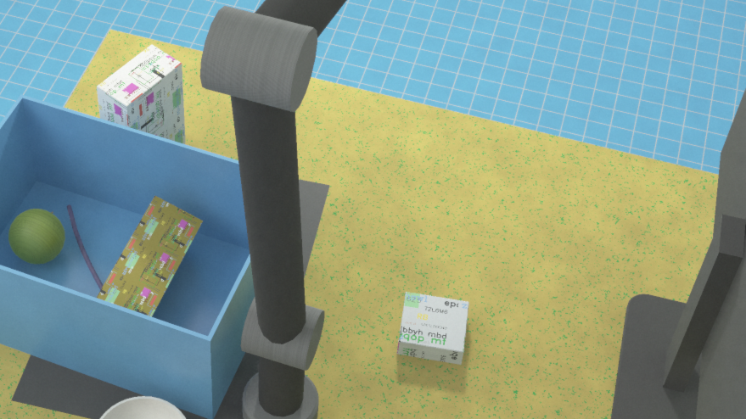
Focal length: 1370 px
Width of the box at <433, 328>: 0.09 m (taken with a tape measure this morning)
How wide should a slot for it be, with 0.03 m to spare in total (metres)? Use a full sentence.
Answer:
Going by the figure you gave, it's 0.12 m.
